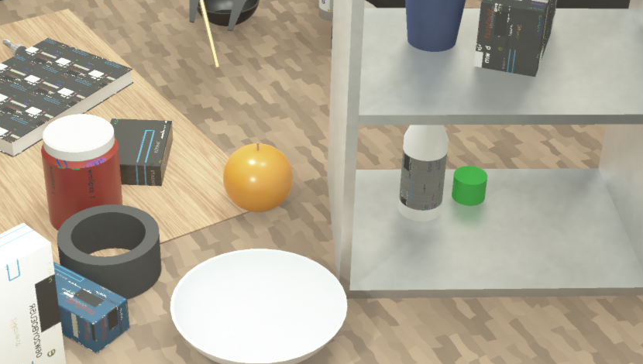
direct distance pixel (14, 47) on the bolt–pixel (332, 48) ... 1.7 feet
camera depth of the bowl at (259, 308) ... 4 feet
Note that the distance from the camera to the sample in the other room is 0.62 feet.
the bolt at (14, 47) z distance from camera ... 5.3 feet
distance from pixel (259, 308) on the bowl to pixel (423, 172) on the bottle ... 0.8 feet
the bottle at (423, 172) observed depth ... 4.2 feet
